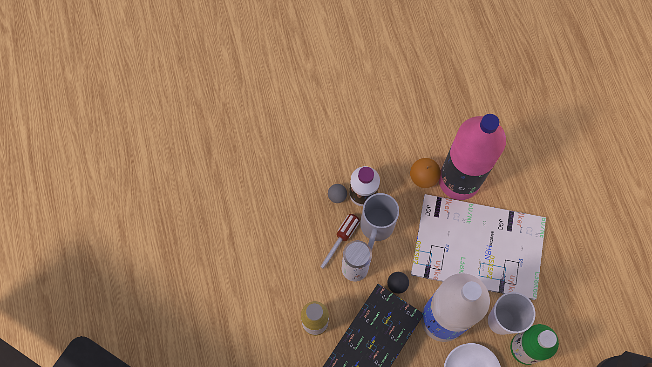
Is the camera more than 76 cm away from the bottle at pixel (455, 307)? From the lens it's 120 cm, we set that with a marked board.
yep
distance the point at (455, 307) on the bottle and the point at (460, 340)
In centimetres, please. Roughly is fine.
26 cm
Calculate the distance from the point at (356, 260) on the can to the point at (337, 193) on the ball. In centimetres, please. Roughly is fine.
18 cm
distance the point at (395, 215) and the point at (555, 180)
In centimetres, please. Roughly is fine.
34 cm
